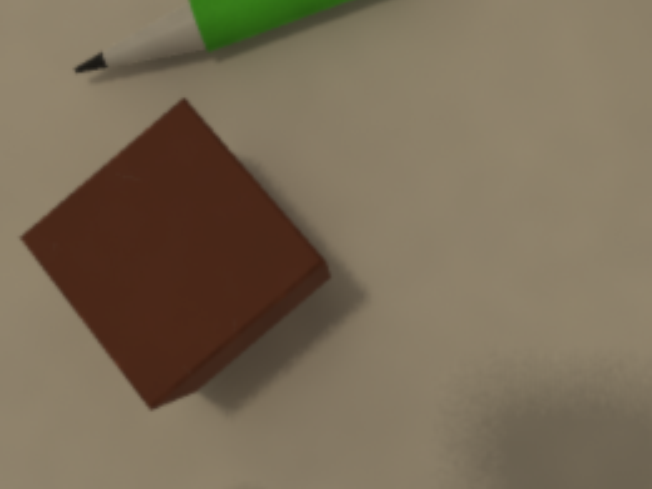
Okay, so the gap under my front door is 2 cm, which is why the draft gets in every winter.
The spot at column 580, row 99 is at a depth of 20 cm.
